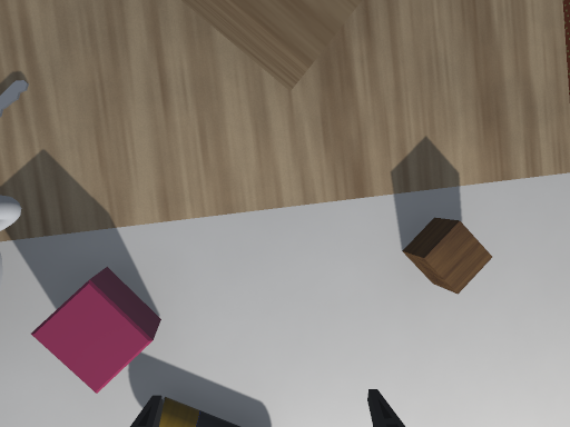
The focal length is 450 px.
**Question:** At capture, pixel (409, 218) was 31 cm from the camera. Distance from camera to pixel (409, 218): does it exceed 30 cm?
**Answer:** yes

